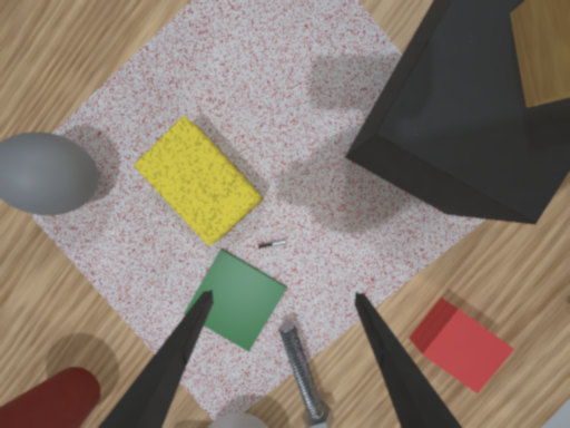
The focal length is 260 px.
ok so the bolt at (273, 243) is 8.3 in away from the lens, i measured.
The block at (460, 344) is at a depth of 7.6 in.
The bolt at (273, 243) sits 8.3 in from the camera.
